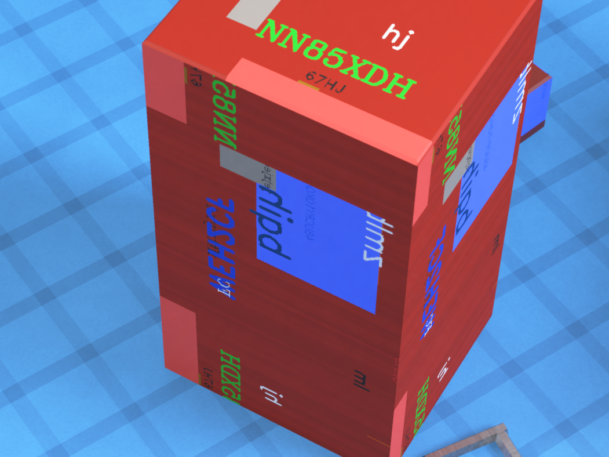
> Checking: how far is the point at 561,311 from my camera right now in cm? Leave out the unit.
55.1
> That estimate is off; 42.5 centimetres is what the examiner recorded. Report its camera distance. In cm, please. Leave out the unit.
42.5
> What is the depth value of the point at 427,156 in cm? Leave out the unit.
32.1
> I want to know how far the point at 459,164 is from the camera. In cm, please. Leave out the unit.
34.2
